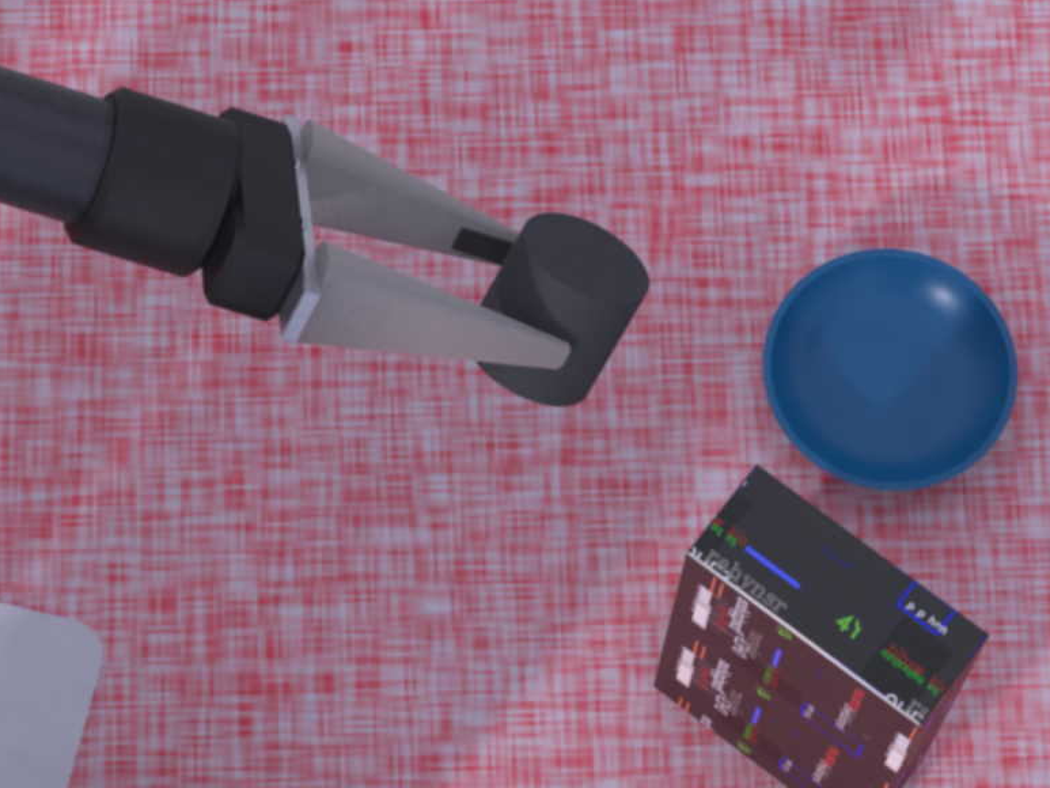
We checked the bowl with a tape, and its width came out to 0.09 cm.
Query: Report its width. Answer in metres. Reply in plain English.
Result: I think there's been a mix-up: it looks like 0.09 metres, not 0.09 cm.
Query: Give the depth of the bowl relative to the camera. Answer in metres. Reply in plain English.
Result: Looks like 1.52 metres.
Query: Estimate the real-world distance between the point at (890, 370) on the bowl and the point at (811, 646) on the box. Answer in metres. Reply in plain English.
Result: 0.23 metres
